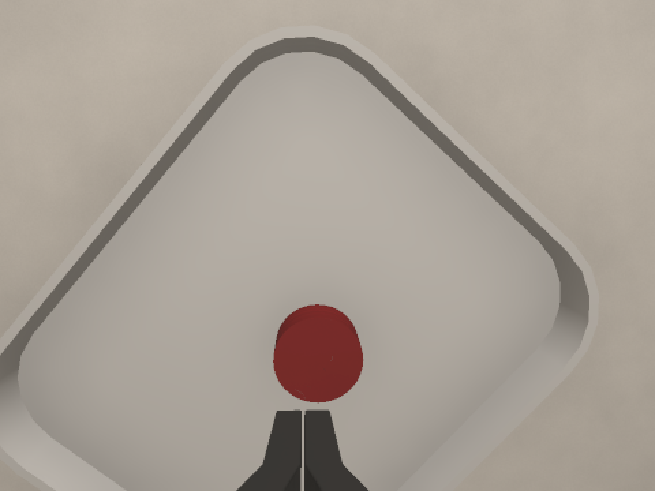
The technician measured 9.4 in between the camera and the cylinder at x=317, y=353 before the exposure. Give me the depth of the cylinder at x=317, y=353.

9.4 in

